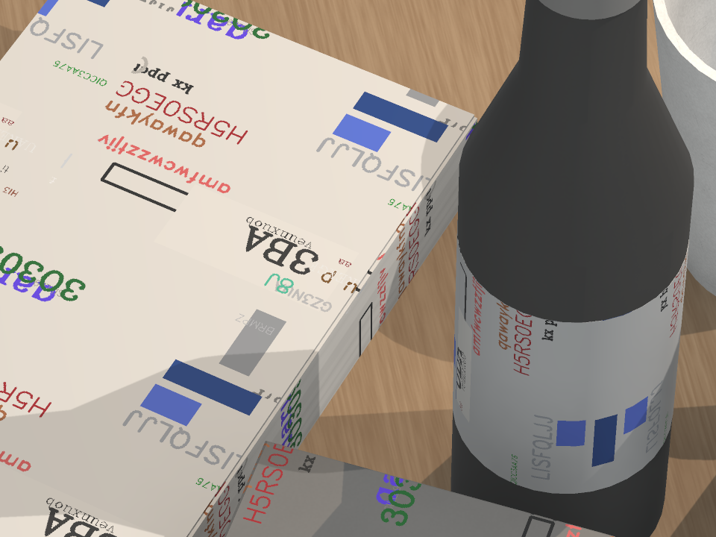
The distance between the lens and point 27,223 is 122.8 cm.
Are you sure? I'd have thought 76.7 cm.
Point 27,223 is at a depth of 122.8 cm.
